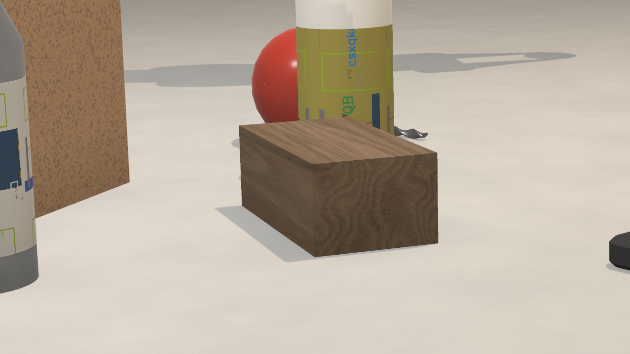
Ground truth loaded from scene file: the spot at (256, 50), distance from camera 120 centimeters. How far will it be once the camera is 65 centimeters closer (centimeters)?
55 centimeters

